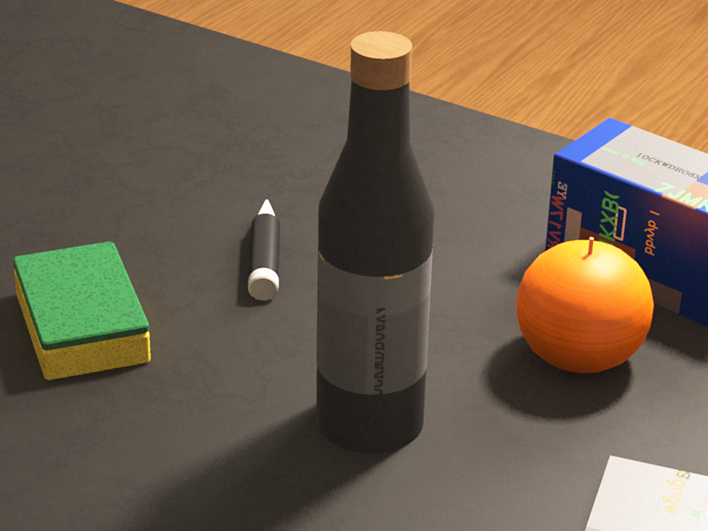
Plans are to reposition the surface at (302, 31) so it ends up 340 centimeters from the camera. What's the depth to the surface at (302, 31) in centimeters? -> 345.9
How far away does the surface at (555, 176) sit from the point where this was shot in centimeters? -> 113.3
